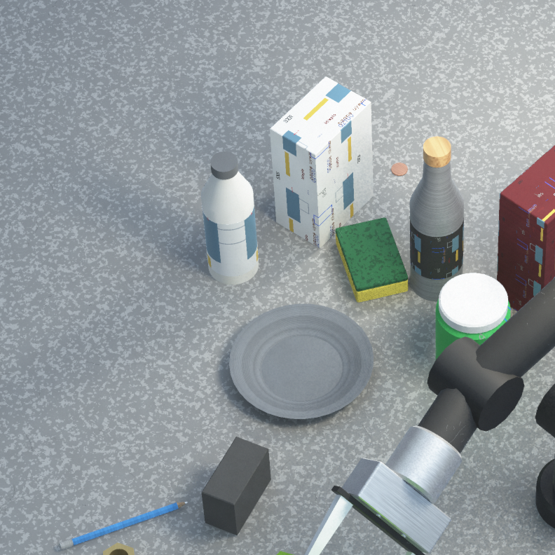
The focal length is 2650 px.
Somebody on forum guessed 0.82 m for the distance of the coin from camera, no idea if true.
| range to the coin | 3.13 m |
